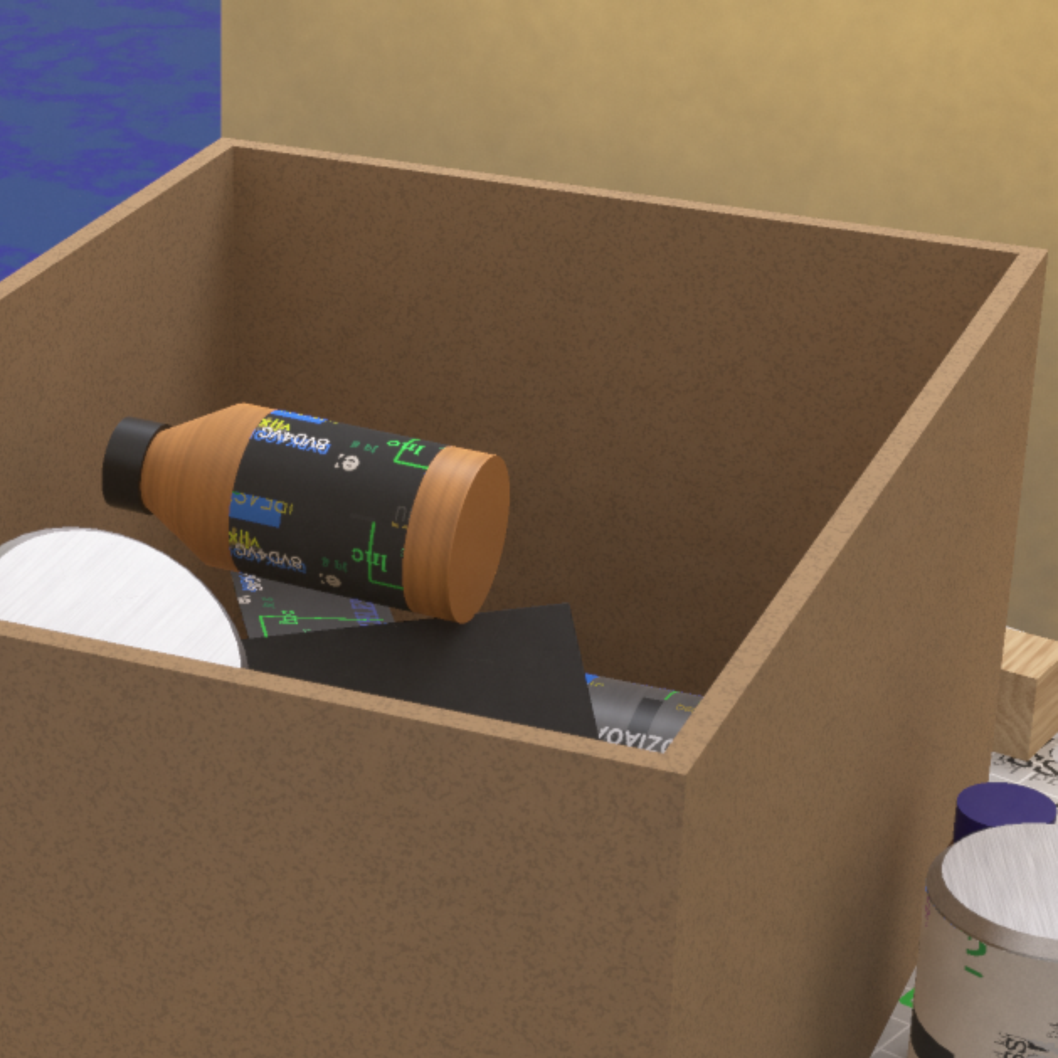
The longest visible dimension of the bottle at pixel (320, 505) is 12.9 centimetres.
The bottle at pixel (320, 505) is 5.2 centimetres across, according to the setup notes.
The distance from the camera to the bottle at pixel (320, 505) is 99.8 centimetres.
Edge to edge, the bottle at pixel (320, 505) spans 5.2 centimetres.
